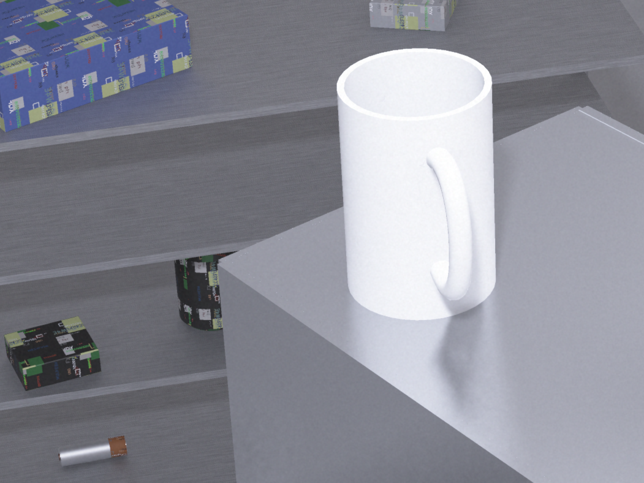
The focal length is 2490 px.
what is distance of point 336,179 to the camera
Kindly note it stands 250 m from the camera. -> About 252.5 cm, going by the photo. Is 250 m a typo?
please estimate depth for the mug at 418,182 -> 106.5 cm.
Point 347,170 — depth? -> 108.5 cm.
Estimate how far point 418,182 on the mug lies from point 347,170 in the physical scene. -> 3.7 cm.
